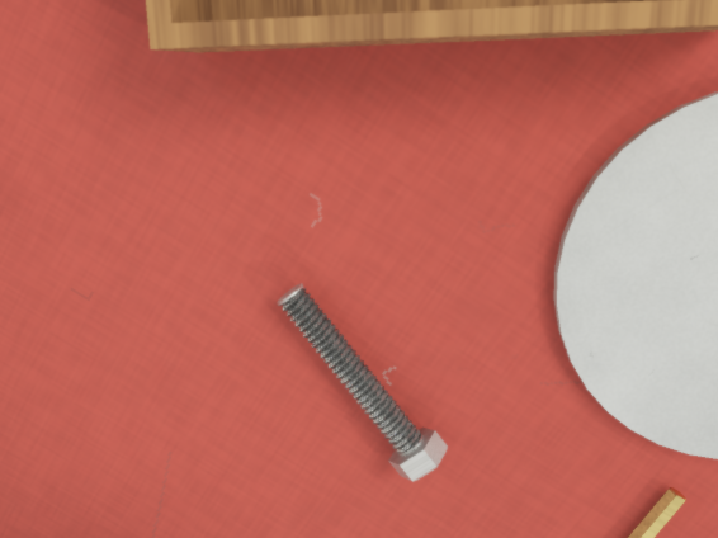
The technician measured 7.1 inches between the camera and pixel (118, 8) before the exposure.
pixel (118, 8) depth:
7.1 inches.
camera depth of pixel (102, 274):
7.7 inches.
